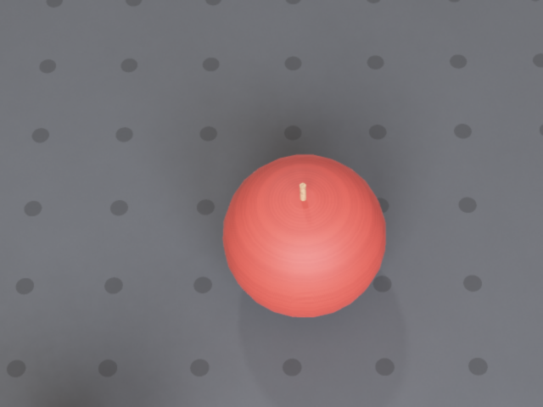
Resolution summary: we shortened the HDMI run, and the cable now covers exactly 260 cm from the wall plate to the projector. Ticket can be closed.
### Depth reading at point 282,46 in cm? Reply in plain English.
Approximately 70.8 cm.

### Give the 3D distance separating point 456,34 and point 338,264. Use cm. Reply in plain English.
About 17 cm apart.

